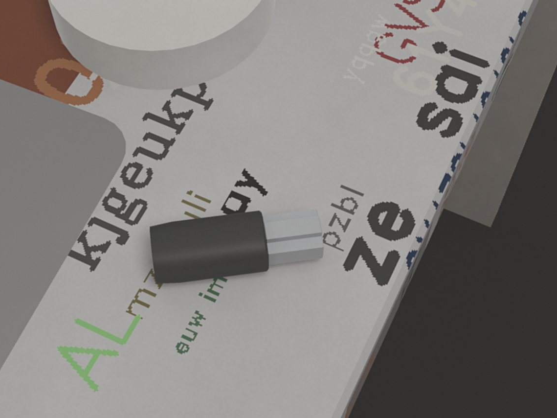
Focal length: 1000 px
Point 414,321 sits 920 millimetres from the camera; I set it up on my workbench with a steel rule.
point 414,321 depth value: 920 millimetres
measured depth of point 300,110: 299 millimetres
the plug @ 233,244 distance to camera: 262 millimetres
